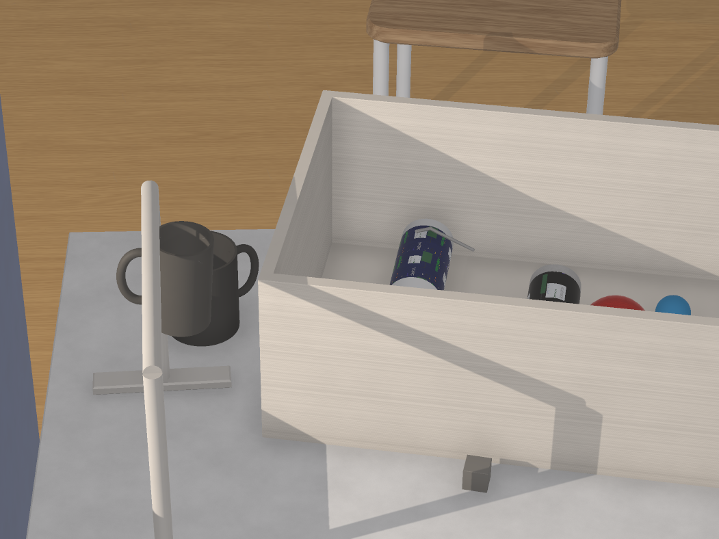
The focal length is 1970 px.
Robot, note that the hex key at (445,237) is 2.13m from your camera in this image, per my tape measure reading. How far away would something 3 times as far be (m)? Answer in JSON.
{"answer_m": 6.39}
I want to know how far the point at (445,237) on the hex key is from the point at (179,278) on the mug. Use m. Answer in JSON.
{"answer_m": 0.39}
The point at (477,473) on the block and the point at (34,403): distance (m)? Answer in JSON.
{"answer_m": 0.72}
